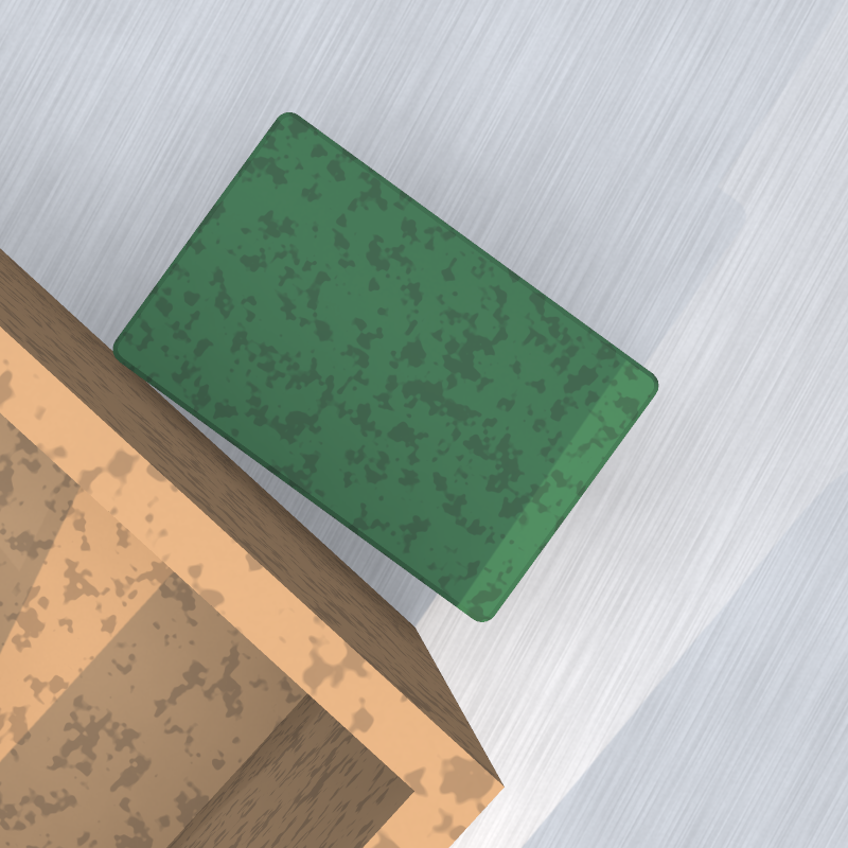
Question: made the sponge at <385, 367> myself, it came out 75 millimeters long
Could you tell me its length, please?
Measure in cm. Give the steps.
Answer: Physical size = 7.5 cm, as given
So the length is 7.5 cm.
